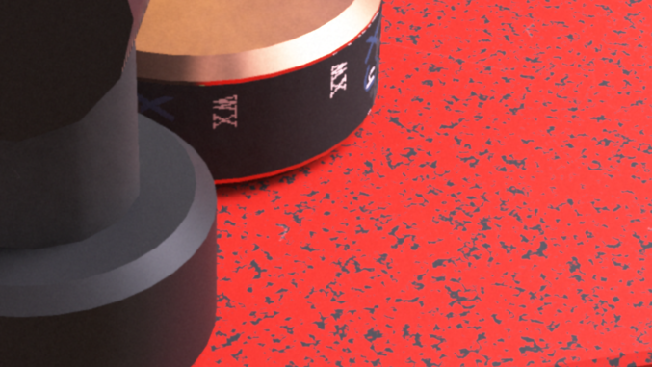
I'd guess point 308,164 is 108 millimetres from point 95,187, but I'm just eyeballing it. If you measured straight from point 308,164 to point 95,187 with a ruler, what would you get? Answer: 95 millimetres.
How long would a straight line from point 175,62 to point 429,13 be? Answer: 104 millimetres.
